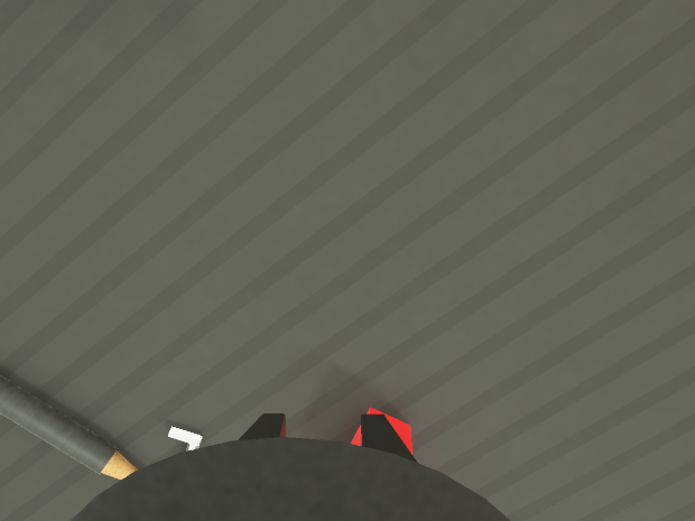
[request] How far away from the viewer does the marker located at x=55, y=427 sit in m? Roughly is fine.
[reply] 0.28 m
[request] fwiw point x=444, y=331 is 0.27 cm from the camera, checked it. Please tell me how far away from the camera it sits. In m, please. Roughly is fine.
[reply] I think there's been a mix-up: it looks like 0.27 m, not 0.27 cm.
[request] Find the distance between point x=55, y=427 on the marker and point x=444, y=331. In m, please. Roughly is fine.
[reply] 0.21 m
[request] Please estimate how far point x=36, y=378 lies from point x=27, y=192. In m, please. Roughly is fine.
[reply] 0.1 m
